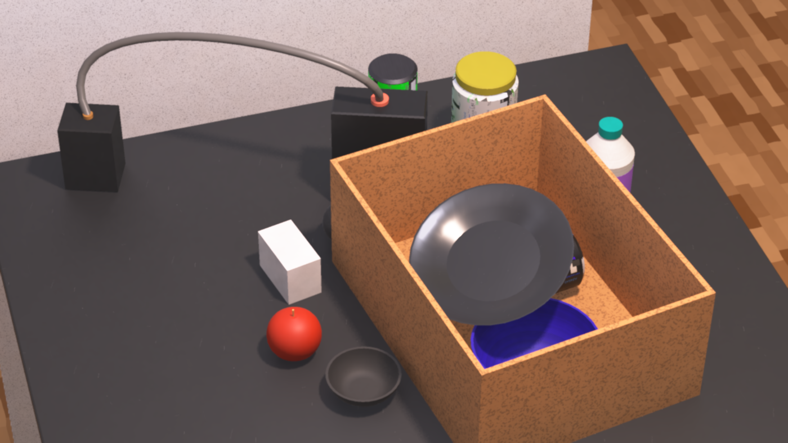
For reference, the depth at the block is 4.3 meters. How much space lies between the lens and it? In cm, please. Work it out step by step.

Depth = 430.0 cm (from the question)
No estimate is needed, so the answer is 430.0 cm.
